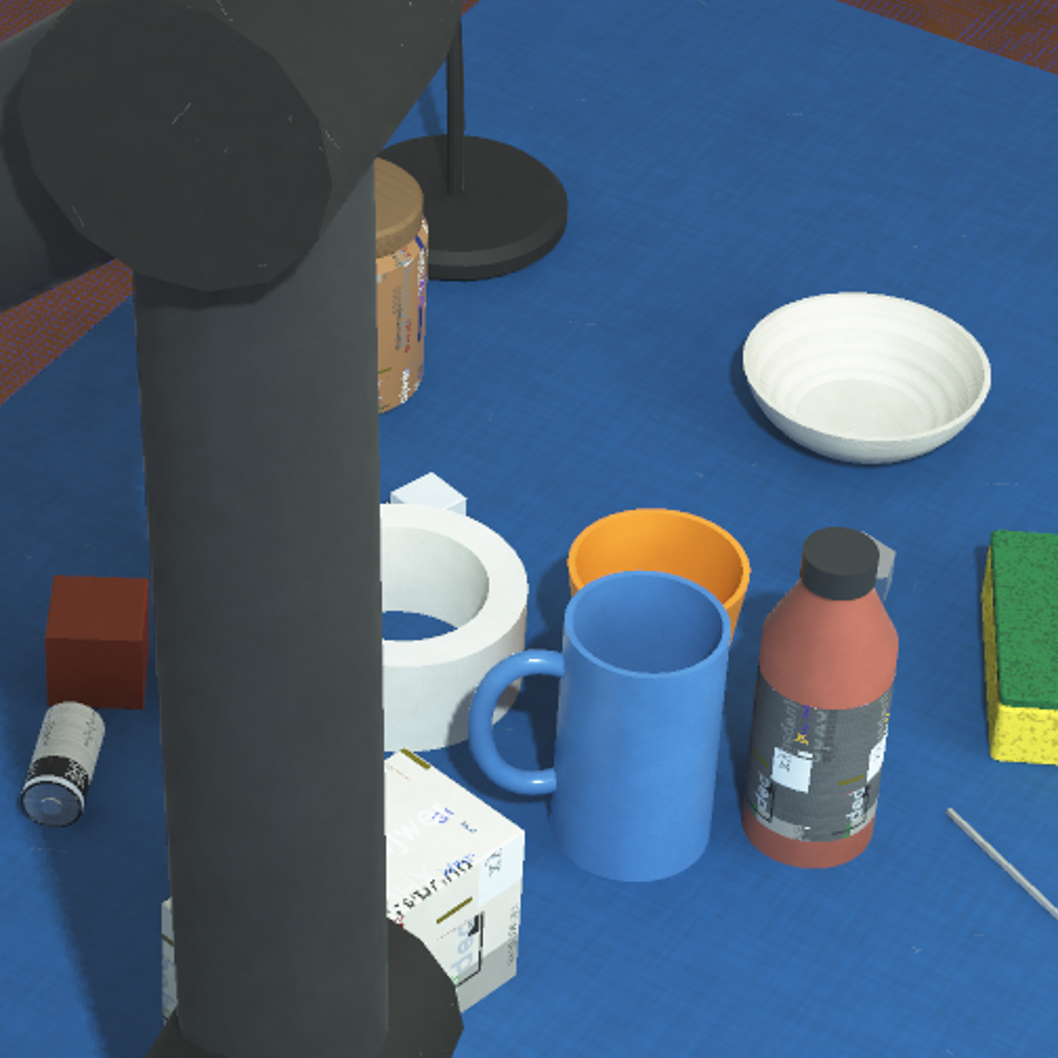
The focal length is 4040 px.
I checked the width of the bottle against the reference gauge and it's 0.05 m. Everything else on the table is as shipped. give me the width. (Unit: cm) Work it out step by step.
True span ≈ 5.0 cm (as stated)
No estimate is needed, so the answer is 5.0 cm.
